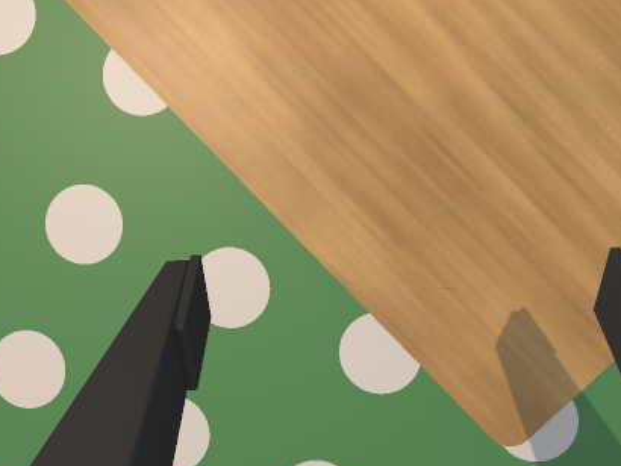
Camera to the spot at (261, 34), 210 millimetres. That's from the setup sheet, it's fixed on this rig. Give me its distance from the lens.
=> 210 millimetres
